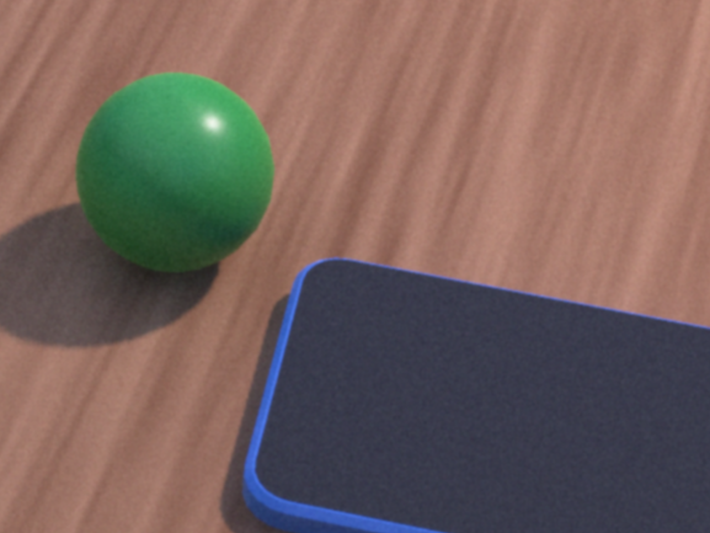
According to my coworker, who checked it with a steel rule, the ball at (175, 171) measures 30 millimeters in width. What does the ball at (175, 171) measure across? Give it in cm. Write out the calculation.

Actual size ≈ 3.0 cm, as given
Answer: 3.0 cm
